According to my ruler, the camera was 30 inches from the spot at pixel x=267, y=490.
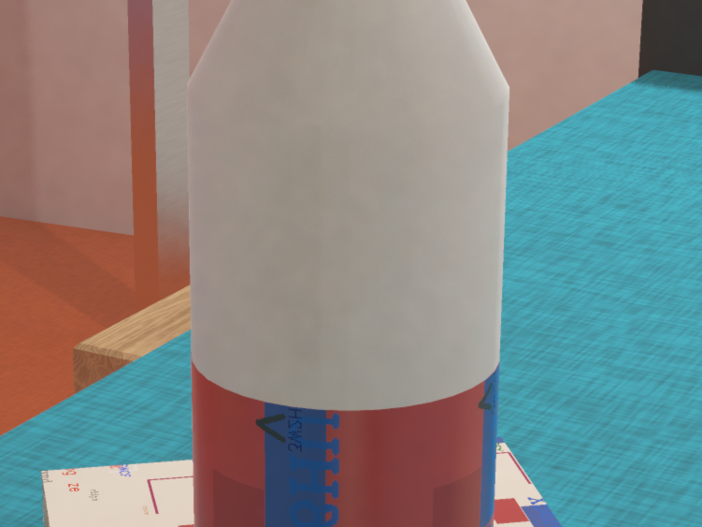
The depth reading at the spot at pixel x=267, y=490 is 30 inches.
